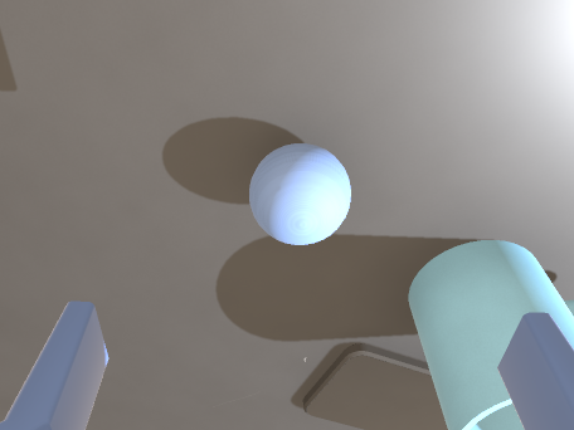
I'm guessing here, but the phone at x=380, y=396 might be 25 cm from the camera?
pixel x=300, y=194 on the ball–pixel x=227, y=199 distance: 5.4 cm
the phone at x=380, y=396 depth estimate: 29.9 cm
